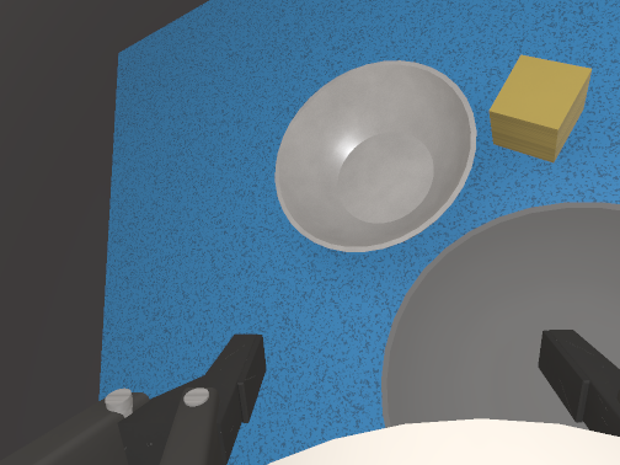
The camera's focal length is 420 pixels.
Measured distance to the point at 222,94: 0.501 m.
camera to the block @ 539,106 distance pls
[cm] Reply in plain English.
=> 27.6 cm.
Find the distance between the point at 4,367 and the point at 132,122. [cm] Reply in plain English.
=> 214.3 cm
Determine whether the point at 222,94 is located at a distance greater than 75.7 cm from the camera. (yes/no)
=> no
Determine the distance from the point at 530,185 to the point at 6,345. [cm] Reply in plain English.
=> It comes to 255.9 cm.
